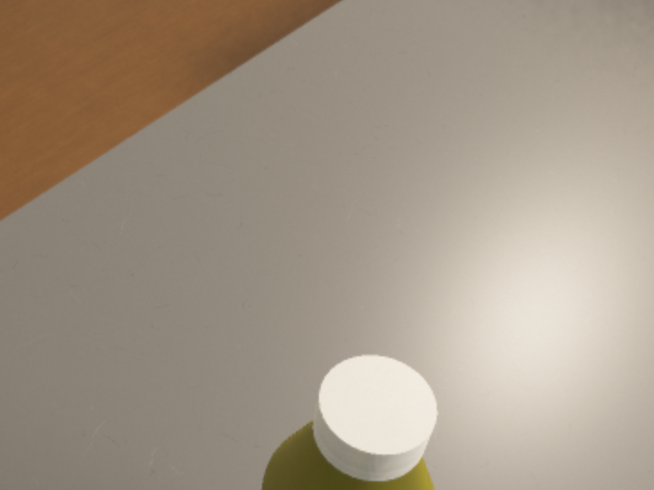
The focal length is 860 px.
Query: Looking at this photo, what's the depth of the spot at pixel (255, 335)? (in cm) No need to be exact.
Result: 43
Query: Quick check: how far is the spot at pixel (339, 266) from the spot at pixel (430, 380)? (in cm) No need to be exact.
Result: 8
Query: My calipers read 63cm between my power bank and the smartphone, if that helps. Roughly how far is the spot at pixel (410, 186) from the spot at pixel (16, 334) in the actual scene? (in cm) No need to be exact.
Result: 24
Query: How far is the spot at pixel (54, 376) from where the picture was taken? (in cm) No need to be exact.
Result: 39
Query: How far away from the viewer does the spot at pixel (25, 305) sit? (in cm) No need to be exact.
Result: 42
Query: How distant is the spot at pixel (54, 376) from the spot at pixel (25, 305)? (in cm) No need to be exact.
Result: 5
